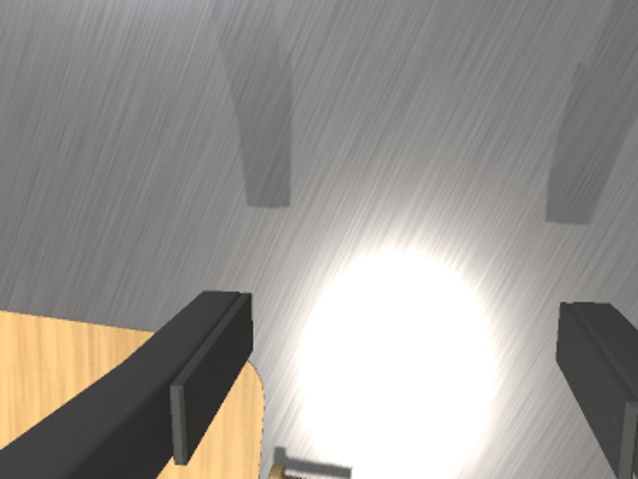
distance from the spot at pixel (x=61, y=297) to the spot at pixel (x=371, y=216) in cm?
9.4
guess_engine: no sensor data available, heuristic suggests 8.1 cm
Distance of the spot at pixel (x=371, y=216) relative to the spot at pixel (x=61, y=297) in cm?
9.4
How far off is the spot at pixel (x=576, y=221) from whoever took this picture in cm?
13.5
